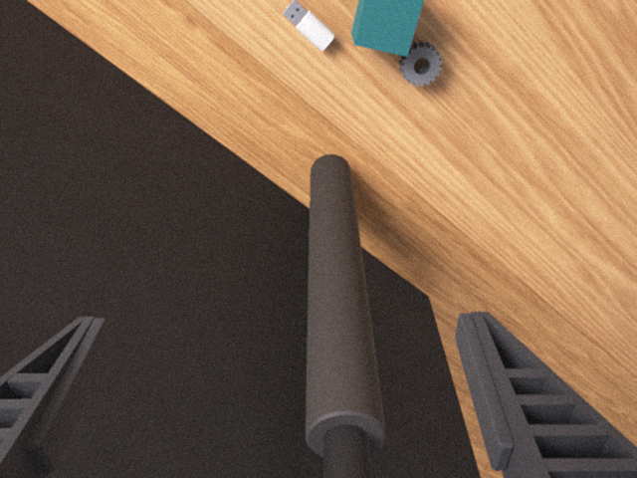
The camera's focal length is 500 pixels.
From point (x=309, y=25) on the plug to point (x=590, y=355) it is 142 cm.
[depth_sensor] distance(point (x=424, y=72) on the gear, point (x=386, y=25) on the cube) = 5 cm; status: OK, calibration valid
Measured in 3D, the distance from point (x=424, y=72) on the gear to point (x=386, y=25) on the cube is 5 cm.
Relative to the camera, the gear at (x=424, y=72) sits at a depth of 33 cm.
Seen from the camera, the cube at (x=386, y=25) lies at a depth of 29 cm.
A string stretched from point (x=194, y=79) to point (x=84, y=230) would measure 45 cm.
